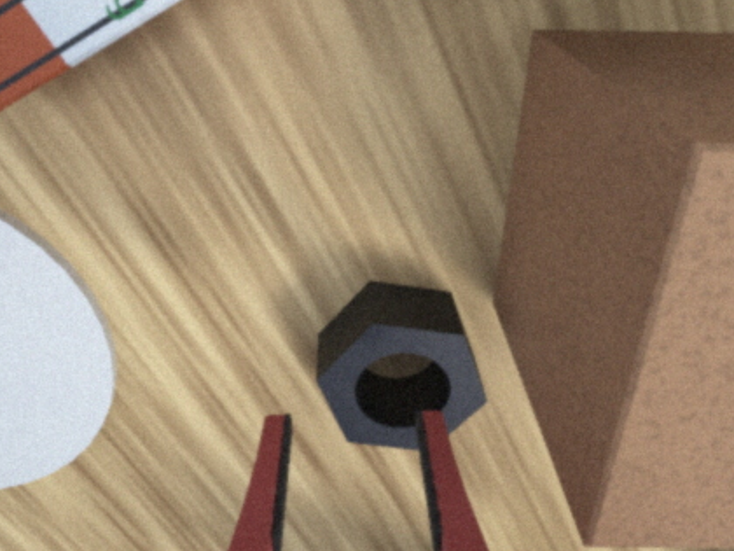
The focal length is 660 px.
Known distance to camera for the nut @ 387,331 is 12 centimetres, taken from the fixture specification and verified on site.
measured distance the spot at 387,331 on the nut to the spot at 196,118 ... 5.1 centimetres.
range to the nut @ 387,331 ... 12 centimetres.
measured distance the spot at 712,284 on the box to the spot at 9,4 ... 8.2 centimetres.
